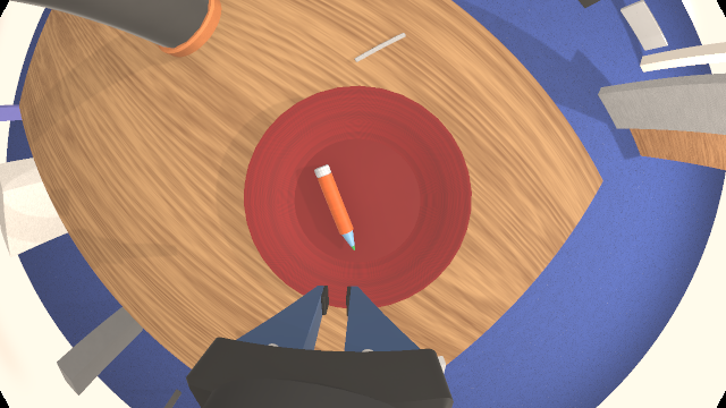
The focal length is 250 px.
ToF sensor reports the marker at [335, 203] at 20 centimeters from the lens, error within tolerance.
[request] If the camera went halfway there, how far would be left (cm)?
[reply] 10 centimeters
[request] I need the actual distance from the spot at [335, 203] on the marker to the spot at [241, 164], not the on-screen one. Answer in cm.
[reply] 9.5 centimeters
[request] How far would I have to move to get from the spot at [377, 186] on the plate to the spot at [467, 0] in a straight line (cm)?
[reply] 97.1 centimeters
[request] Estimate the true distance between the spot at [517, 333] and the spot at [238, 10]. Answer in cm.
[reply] 147.8 centimeters
